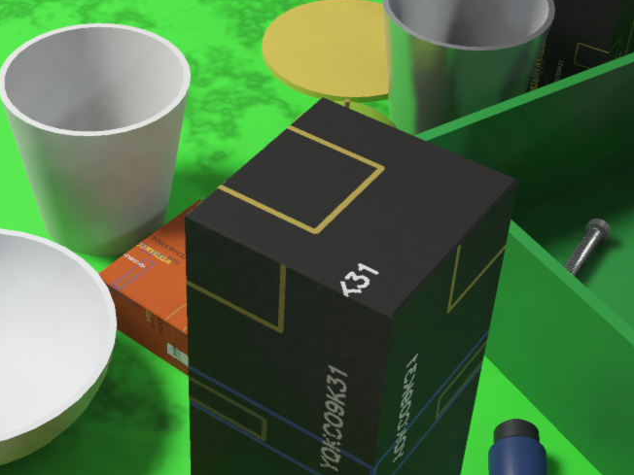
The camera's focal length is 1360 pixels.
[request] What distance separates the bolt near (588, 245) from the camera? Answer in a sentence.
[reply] It's 663 mm away.
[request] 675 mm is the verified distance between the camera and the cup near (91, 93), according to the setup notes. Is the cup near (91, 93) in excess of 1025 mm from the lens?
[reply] No.
